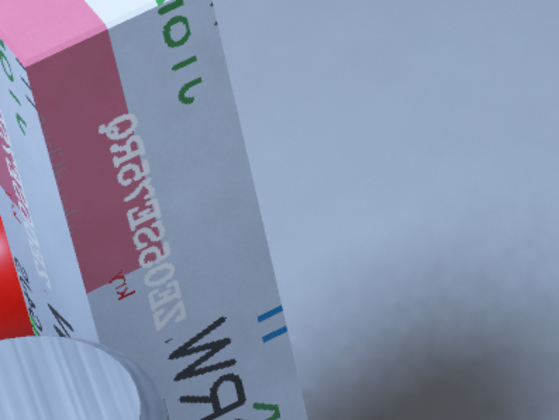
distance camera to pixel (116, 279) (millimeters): 724
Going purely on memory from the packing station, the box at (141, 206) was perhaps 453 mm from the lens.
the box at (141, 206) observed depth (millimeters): 717
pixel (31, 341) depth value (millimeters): 697
